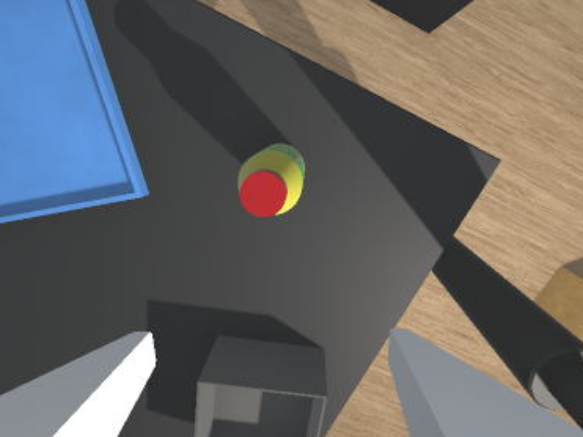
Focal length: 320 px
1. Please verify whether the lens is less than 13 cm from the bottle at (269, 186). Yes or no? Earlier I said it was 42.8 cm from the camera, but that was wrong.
No.
